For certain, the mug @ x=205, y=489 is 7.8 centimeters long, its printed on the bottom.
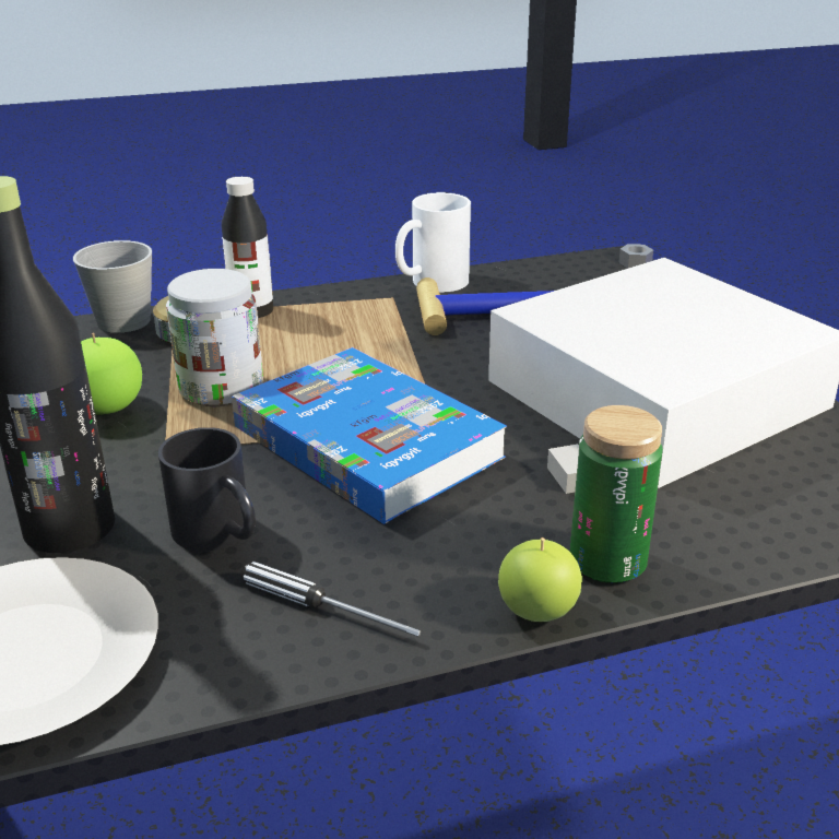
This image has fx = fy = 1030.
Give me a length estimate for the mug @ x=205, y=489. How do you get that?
True size ≈ 7.8 cm (from the question)
There's nothing to calculate: the length is 7.8 cm.
